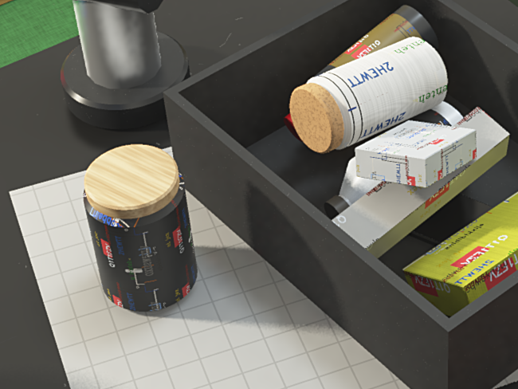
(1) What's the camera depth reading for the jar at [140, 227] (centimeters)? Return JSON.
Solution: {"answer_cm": 133}
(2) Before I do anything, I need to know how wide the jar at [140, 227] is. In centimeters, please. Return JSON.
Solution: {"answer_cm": 9}
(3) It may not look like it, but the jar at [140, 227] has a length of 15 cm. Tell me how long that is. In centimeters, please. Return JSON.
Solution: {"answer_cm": 15}
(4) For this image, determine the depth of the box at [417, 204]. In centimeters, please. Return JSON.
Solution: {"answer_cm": 135}
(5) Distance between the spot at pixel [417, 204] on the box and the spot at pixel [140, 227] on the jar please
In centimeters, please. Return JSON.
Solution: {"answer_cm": 24}
